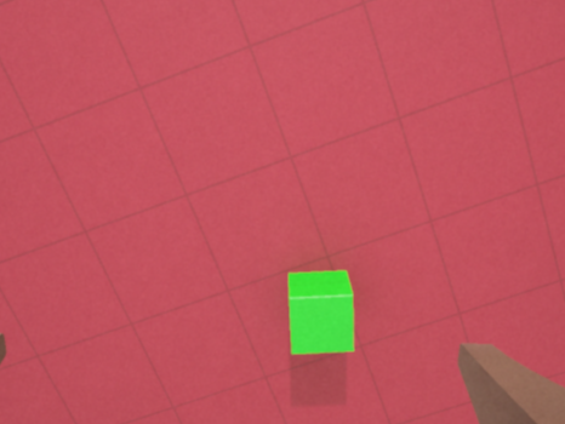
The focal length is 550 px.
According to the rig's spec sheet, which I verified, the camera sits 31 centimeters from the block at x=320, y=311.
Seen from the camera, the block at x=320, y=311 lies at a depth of 31 centimeters.
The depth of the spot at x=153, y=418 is 37.3 centimeters.
